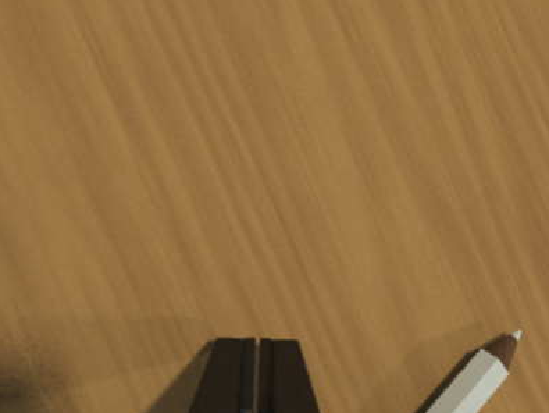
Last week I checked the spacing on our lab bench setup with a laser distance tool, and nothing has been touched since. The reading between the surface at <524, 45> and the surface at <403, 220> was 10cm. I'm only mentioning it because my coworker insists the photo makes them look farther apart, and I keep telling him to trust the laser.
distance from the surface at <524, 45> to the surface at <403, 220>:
10cm
